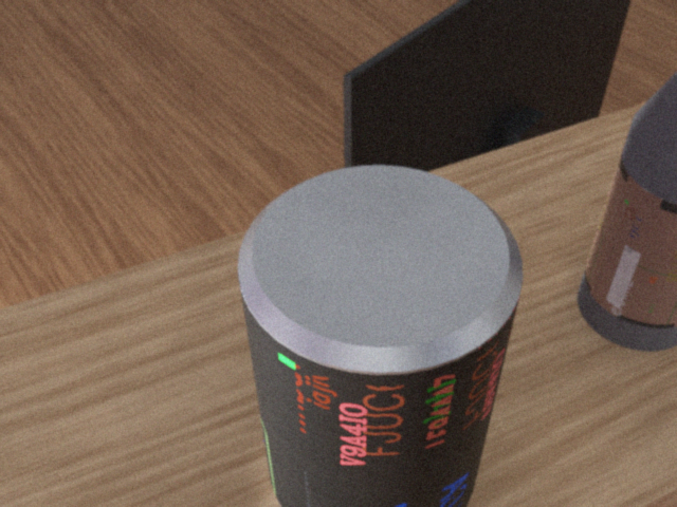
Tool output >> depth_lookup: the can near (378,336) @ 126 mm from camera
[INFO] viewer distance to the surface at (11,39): 1106 mm
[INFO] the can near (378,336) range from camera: 126 mm
